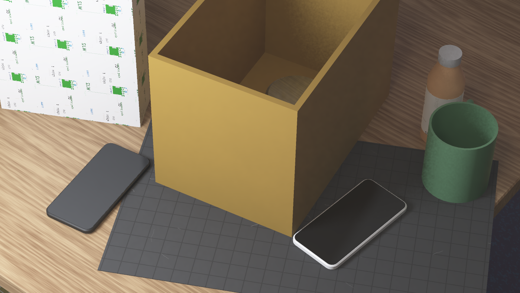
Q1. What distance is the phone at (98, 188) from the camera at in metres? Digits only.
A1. 1.78

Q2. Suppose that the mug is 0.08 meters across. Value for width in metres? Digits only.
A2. 0.08

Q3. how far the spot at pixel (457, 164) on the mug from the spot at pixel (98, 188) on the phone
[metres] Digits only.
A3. 0.43

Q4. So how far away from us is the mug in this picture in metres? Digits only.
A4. 1.61

